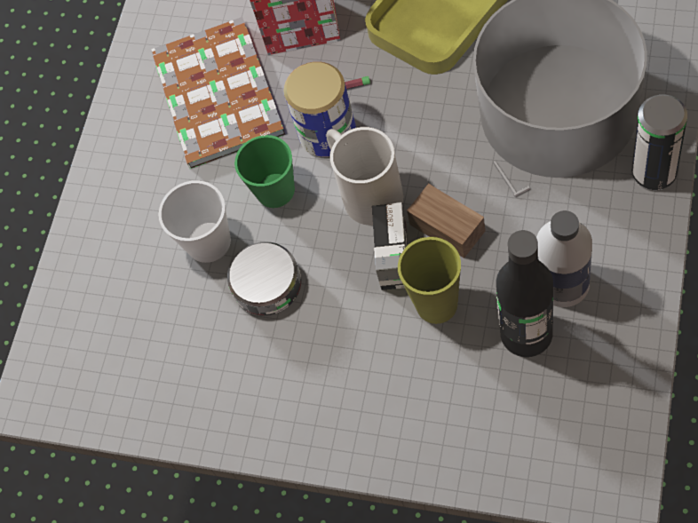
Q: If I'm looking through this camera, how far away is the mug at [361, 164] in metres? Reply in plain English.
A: Seen from the camera, the mug at [361, 164] lies at a depth of 1.56 meters.
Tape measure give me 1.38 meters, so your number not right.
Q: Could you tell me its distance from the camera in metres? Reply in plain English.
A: The mug at [361, 164] has a depth from the camera of 1.38 meters.
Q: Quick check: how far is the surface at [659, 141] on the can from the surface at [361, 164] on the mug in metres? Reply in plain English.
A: The 3D distance between the surface at [659, 141] on the can and the surface at [361, 164] on the mug comes to 0.32 meters.
